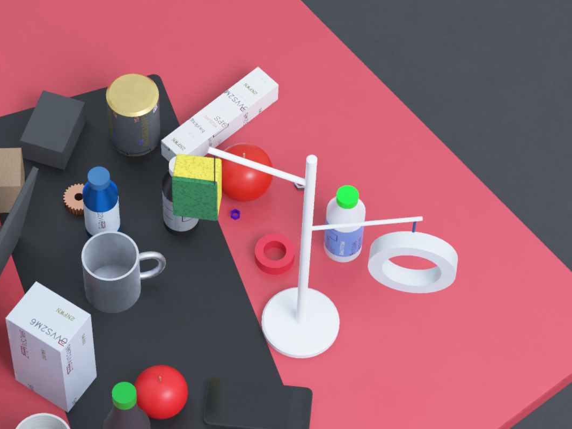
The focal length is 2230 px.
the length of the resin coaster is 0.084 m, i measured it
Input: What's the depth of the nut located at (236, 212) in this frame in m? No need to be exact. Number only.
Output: 3.1
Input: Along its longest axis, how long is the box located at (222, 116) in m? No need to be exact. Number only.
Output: 0.2
